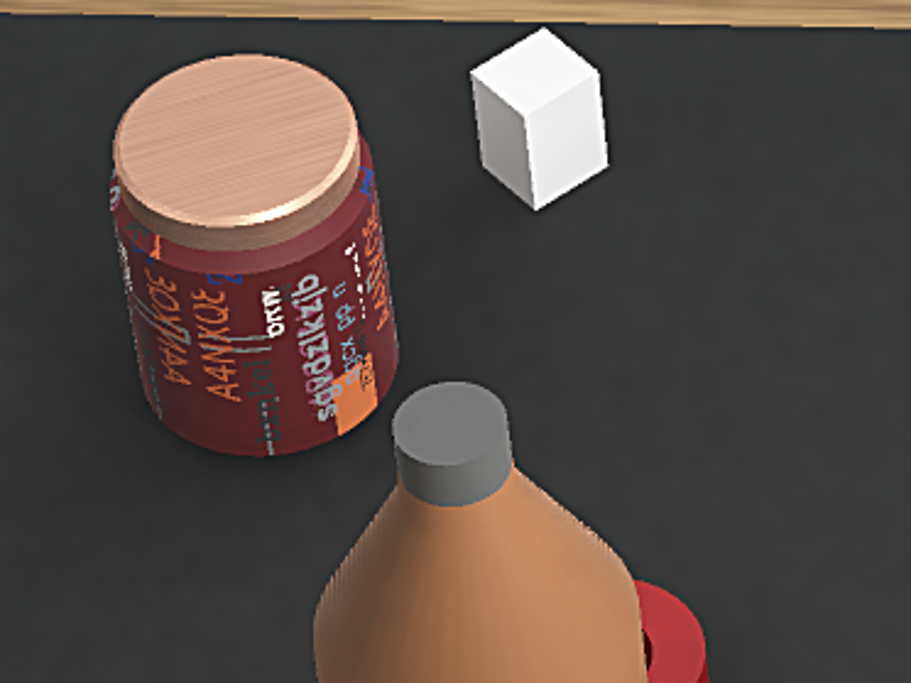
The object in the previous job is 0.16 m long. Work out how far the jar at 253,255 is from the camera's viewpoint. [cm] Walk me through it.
Real size ≈ 12.7 cm
Endpoints: (220, 57), (286, 450)
Size in pixels = √((286 − 220)² + (450 − 57)²) = 399 px
Focal length ≈ 7350 px
Depth = focal length × real size ÷ size in pixels = 7350 × 12.7 ÷ 399 = 233.9 cm
